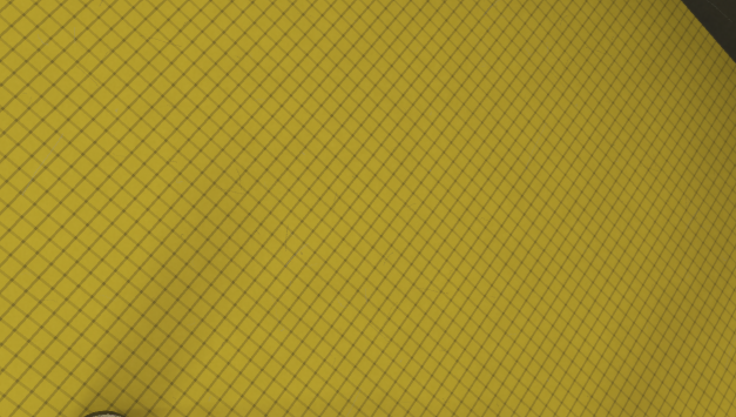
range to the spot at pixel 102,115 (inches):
19
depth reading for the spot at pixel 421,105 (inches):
23
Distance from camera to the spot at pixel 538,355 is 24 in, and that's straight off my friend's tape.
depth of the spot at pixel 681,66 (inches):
28
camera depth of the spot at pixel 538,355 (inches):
24
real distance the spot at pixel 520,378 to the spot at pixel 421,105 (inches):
9
